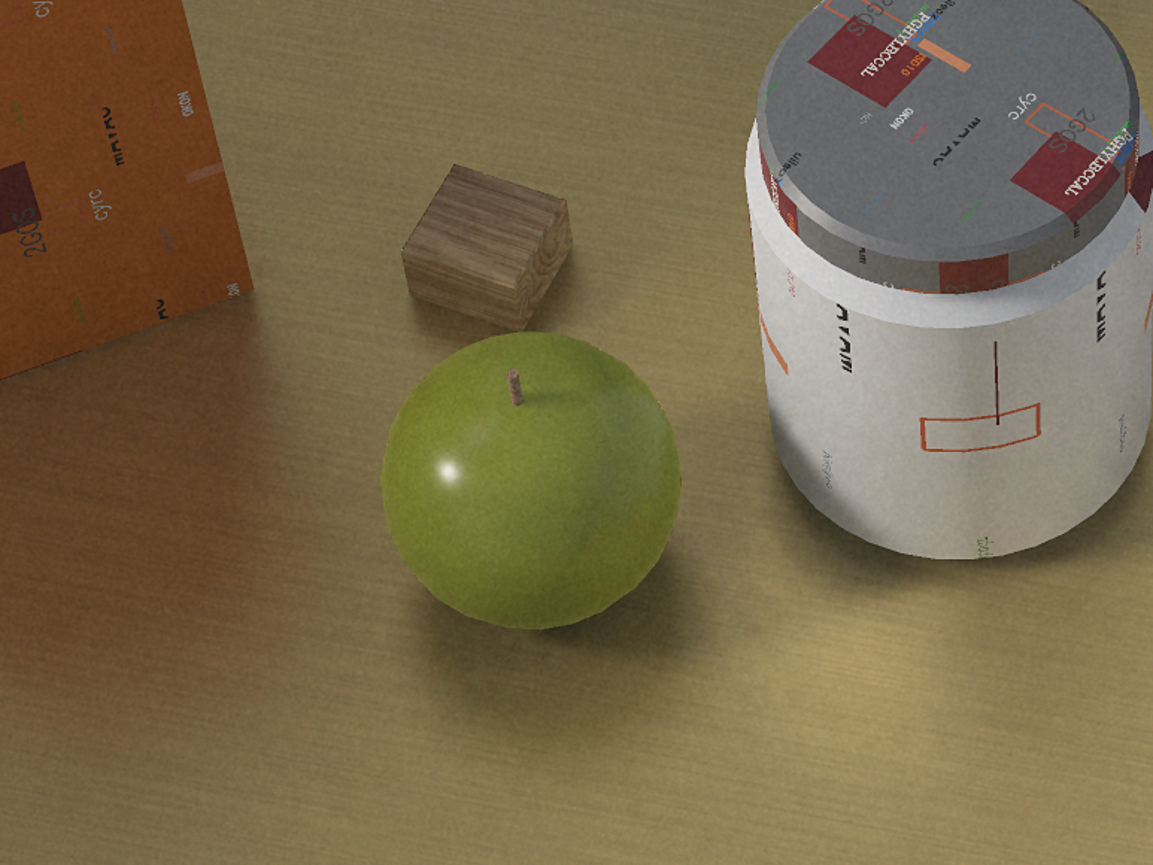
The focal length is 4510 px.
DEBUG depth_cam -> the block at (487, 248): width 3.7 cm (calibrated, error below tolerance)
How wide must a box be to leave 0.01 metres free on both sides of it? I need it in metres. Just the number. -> 0.057
